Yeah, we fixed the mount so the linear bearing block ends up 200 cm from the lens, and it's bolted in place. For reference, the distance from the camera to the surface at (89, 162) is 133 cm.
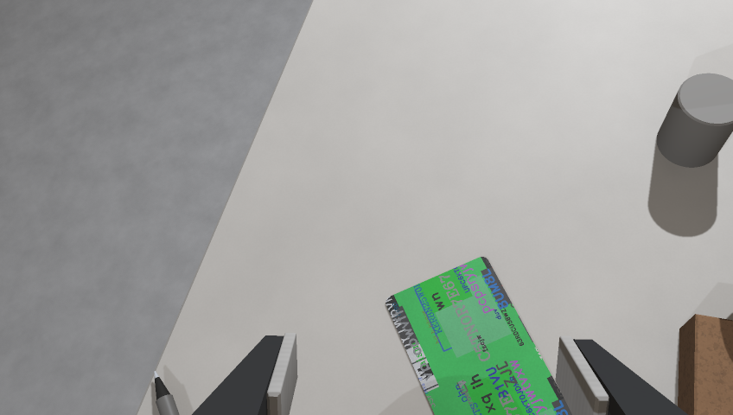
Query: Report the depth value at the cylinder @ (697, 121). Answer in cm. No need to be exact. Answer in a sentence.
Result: The cylinder @ (697, 121) sits 30 cm from the camera.
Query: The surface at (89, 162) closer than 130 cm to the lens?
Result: no
